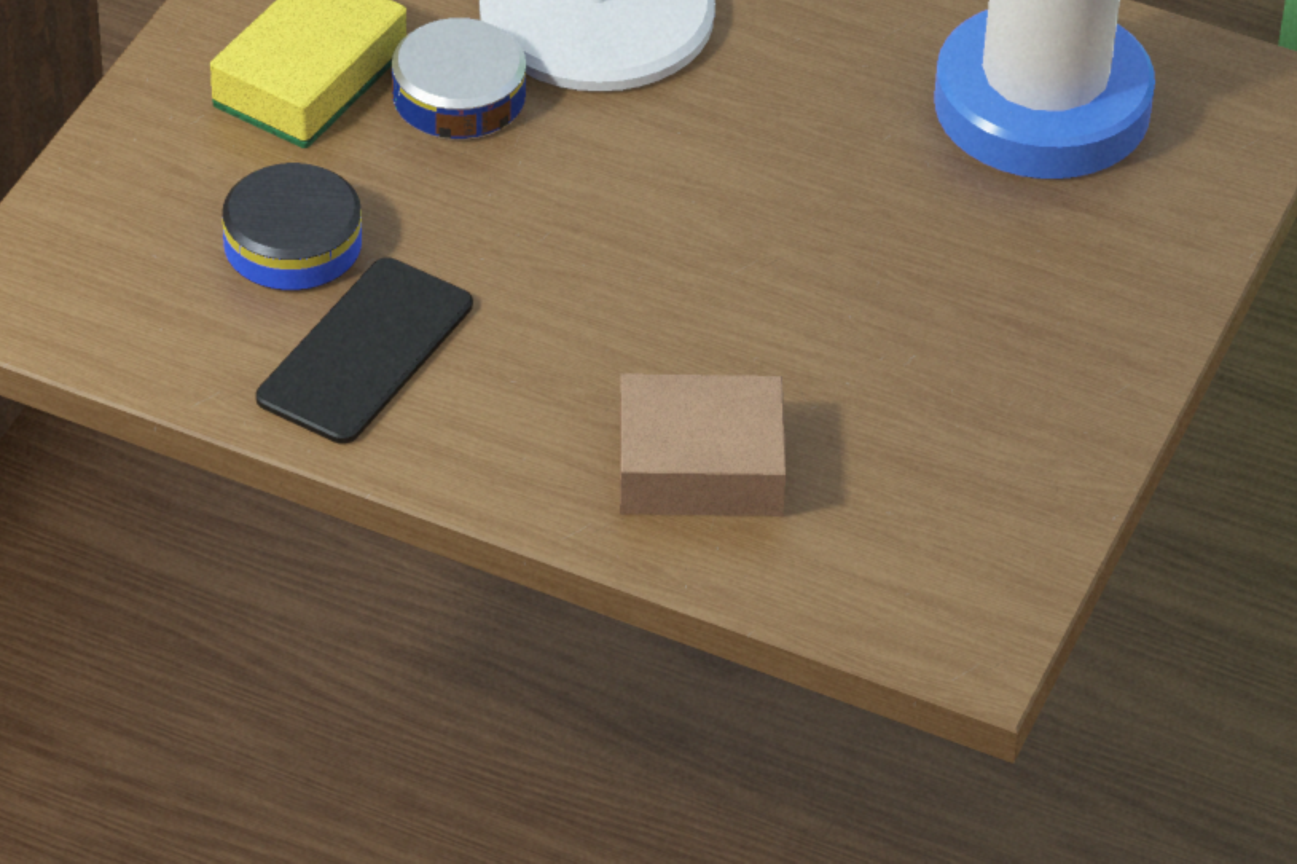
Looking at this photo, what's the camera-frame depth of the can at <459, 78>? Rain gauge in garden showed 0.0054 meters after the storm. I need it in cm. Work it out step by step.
True size ≈ 8.3 cm
Edge pixels: (392, 78), (525, 78)
Size in the image = 525 − 392 = 133 px
Focal length ≈ 4610 px
Depth = focal length × true size / size in the image = 4610 × 8.3 / 133 = 287.7 cm
